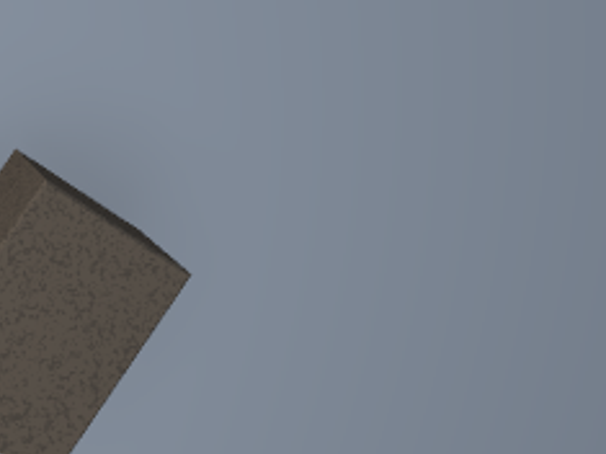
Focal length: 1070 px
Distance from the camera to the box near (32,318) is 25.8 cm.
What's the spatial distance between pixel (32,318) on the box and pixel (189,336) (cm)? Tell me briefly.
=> 8.7 cm
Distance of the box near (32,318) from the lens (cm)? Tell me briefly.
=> The camera is 25.8 cm from the box near (32,318).
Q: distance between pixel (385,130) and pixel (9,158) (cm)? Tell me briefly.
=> Straight line: 12.1 cm.
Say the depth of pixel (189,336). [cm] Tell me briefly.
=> 33.9 cm.
